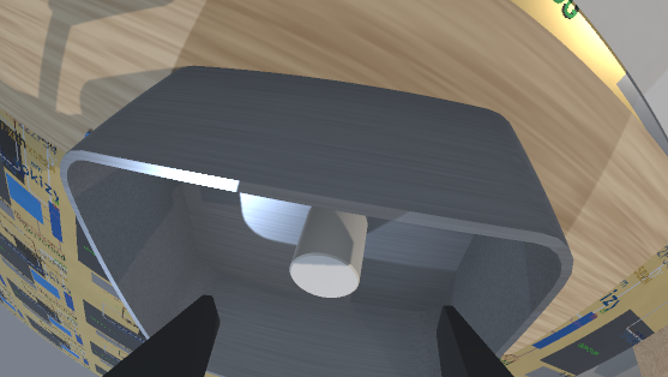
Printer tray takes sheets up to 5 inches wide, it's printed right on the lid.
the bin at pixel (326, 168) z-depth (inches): 4
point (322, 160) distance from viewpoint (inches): 4
